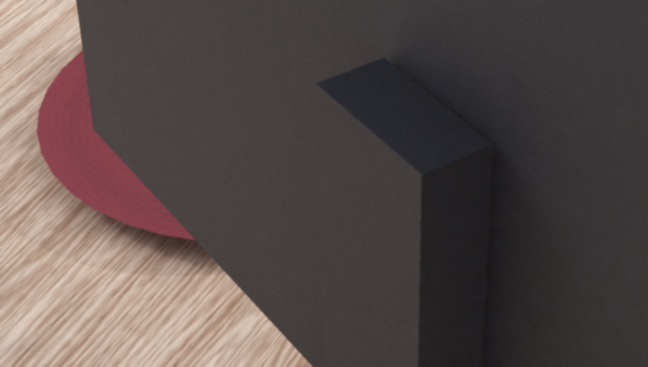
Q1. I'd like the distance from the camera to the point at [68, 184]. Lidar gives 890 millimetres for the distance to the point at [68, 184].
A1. 890 millimetres.

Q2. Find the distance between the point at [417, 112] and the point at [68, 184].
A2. 447 millimetres.

